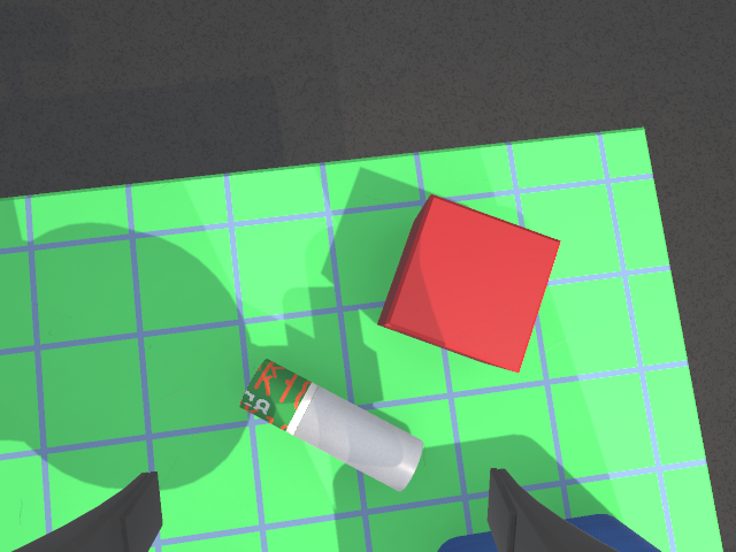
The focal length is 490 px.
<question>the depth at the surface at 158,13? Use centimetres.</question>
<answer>I'd say 118.8cm.</answer>
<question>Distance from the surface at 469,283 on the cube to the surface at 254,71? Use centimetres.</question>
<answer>Looks like 117.6cm.</answer>
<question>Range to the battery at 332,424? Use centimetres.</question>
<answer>18.2cm from the camera.</answer>
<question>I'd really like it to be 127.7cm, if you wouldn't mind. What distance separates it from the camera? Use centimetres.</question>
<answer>18.2cm.</answer>
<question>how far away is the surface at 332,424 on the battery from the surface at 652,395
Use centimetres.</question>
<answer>My estimate is 13.7cm.</answer>
